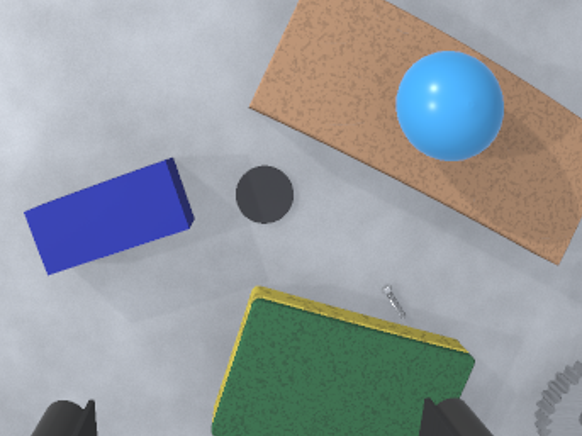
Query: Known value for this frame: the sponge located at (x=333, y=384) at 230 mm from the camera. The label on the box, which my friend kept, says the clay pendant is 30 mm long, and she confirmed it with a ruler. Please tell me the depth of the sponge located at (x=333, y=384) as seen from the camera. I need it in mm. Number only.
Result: 230
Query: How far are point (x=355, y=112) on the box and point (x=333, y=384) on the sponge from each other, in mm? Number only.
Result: 112
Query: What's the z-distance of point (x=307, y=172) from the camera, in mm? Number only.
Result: 239
